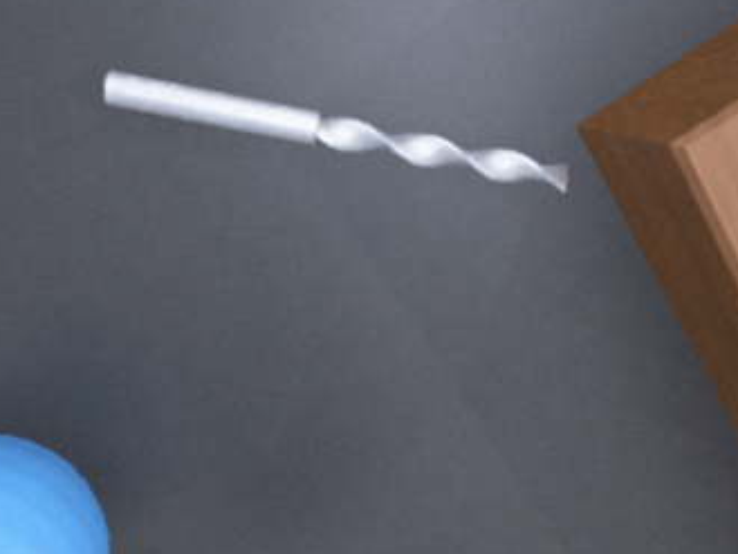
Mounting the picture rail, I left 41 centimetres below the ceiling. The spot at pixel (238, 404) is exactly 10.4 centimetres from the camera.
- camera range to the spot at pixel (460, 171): 9.9 centimetres
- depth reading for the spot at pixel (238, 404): 10.4 centimetres
